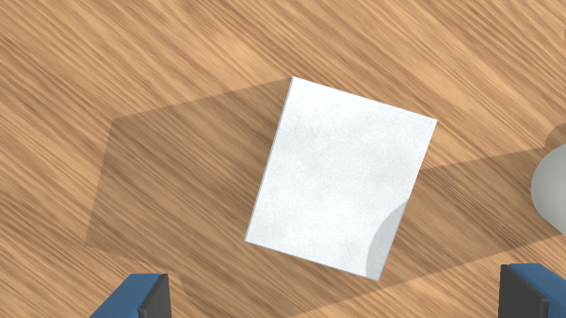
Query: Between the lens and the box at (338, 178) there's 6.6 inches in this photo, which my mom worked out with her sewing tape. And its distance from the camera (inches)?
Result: 6.6
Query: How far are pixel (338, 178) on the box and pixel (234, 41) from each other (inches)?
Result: 3.5
